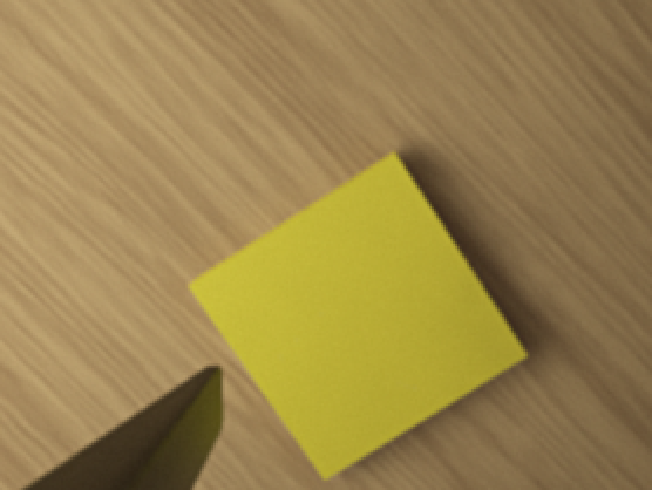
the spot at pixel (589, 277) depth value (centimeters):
22.6
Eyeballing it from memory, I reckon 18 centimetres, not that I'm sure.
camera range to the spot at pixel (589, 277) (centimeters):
22.6
